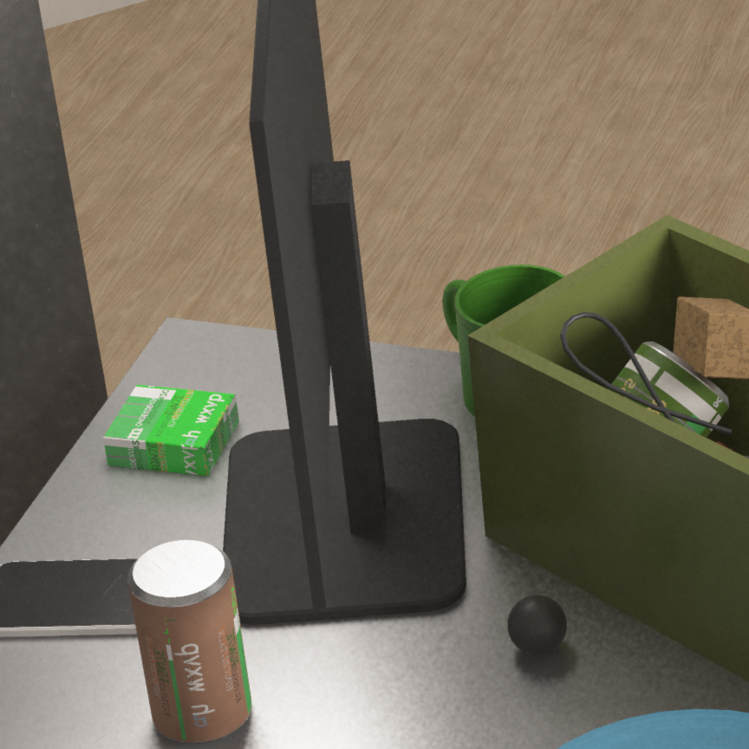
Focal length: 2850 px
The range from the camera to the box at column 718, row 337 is 1.91 m.
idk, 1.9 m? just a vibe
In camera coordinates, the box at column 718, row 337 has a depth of 1.91 m.
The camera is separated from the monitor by 1.86 m.
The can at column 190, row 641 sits 1.8 m from the camera.
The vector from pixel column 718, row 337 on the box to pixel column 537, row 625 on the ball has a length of 0.23 m.
